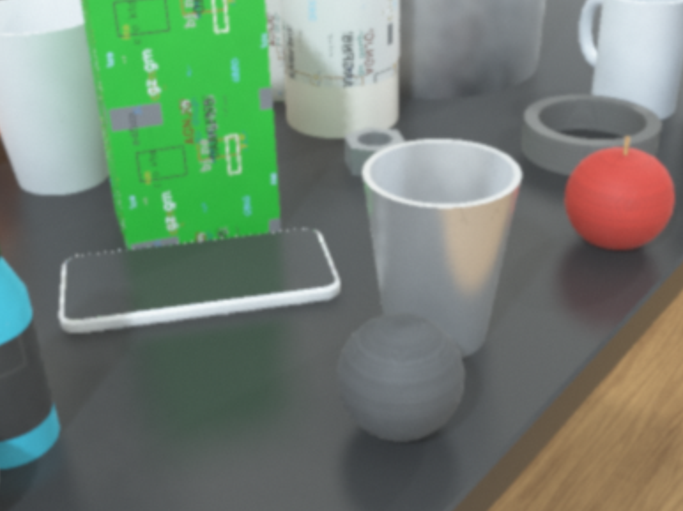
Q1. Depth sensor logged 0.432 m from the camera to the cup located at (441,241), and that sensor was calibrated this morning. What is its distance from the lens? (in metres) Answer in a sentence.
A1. The camera is 0.432 m from the cup located at (441,241).

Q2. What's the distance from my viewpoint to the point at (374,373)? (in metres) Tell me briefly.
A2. 0.396 m from the camera.

